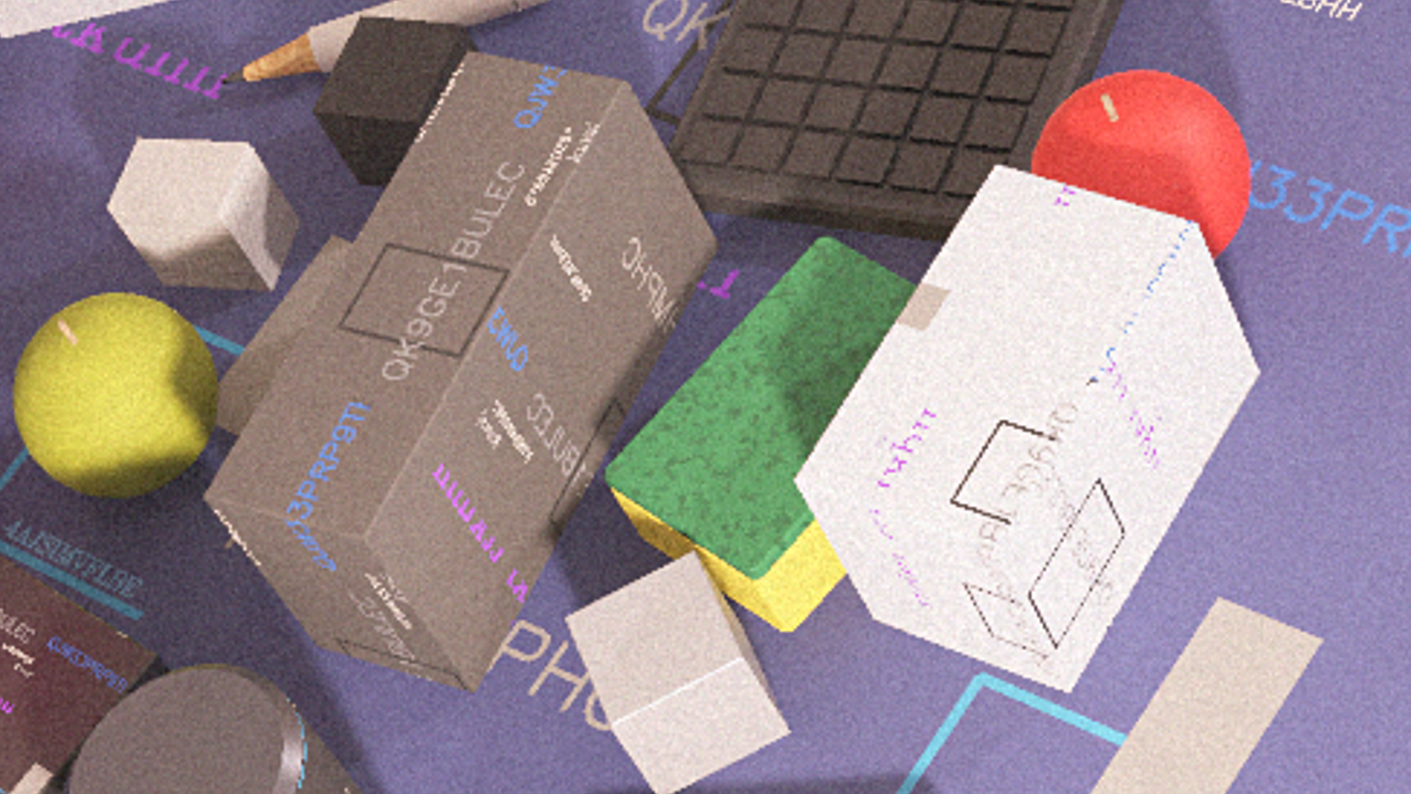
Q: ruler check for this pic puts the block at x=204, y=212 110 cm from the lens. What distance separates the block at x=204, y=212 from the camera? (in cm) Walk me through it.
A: Depth = 110.0 cm (from the question)
Answer: 110.0 cm
